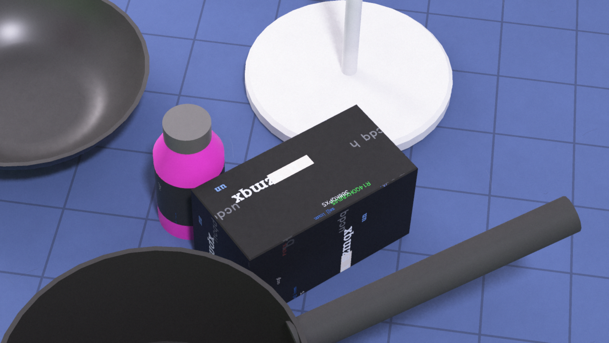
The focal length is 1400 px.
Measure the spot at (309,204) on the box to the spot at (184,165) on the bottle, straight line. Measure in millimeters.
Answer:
81
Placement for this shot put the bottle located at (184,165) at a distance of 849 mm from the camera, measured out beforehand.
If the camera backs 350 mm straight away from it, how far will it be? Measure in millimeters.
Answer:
1199
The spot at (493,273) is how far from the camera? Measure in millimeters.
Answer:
890
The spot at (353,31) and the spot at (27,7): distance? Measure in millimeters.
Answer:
237
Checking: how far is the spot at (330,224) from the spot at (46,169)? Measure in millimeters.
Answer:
213
